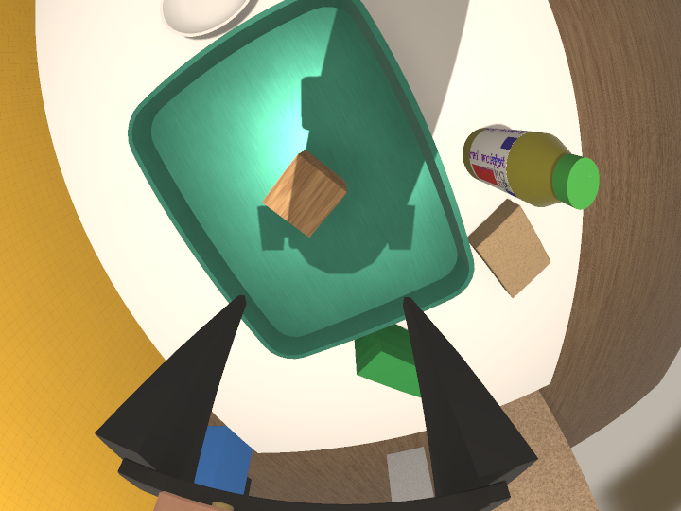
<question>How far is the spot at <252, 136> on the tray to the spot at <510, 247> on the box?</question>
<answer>25.4 cm</answer>
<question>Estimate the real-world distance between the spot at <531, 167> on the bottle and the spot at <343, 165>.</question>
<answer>14.4 cm</answer>
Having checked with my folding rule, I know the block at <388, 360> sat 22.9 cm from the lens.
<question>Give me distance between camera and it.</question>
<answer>22.9 cm</answer>
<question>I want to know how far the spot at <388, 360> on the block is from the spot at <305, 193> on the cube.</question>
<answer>15.5 cm</answer>
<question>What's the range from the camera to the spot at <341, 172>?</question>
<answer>21.4 cm</answer>
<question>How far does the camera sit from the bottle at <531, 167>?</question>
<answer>12.6 cm</answer>
